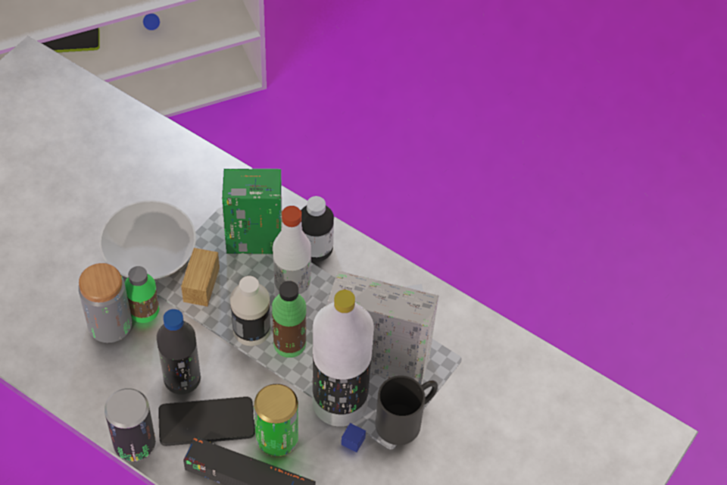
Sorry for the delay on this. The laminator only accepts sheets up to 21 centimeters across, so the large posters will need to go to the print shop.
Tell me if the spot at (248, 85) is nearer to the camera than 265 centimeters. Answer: no
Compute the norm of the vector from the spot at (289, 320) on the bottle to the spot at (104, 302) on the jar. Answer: 29 centimeters
